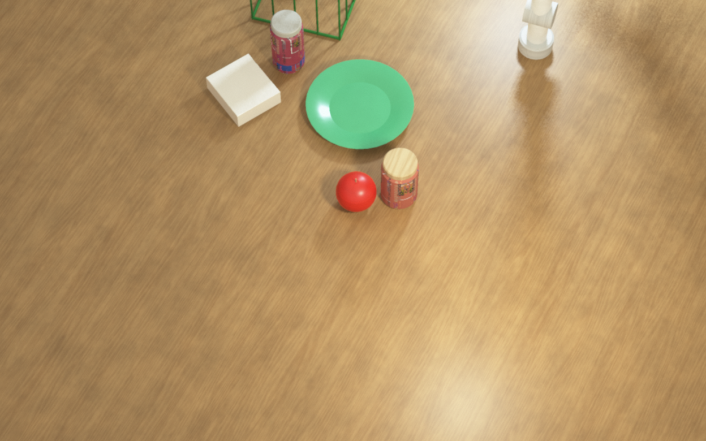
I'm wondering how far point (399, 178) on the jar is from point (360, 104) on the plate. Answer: Roughly 0.27 metres.
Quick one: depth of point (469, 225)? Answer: Roughly 3.04 metres.
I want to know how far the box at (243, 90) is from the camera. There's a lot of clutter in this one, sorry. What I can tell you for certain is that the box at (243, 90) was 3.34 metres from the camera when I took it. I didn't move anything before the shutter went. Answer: 3.34 metres.
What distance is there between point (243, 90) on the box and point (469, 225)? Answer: Roughly 0.54 metres.
